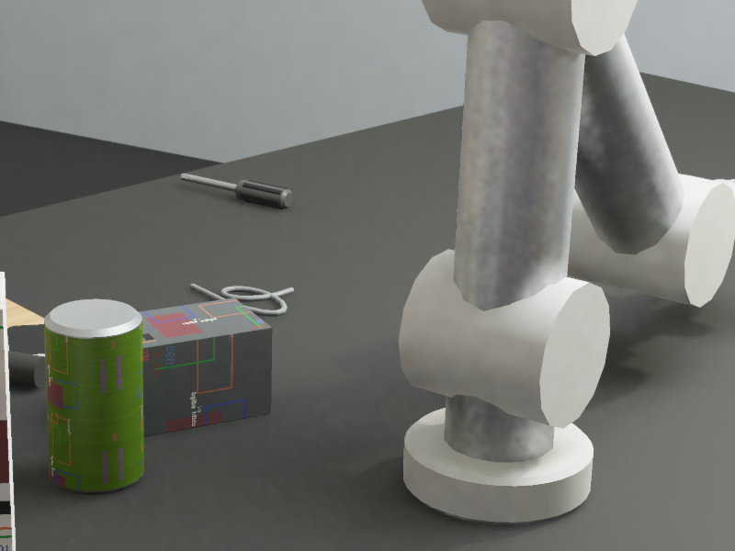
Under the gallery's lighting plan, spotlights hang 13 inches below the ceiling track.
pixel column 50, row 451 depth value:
47.9 inches.
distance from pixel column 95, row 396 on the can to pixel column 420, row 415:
11.1 inches.
